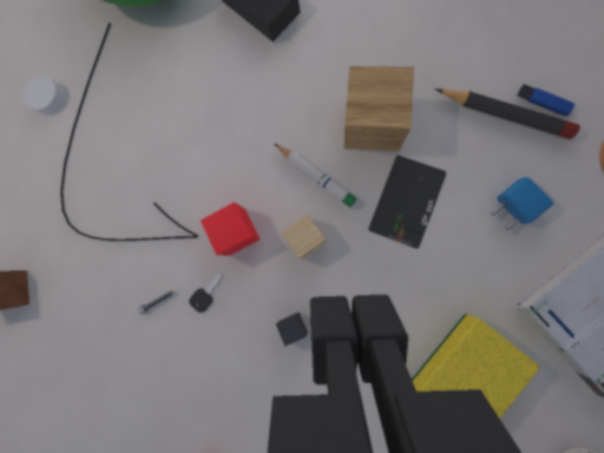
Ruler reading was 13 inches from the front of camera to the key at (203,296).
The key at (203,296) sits 13 inches from the camera.
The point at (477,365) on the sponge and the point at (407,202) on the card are 6 inches apart.
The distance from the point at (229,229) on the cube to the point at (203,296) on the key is 3 inches.
